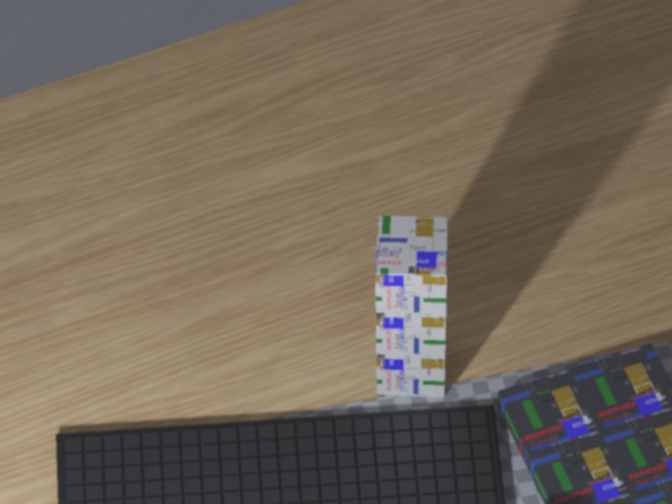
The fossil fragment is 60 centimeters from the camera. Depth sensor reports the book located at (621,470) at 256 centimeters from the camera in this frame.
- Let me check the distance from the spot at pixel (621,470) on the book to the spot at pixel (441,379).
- ~15 centimeters
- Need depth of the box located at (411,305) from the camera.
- ~253 centimeters
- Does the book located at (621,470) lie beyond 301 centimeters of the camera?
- No
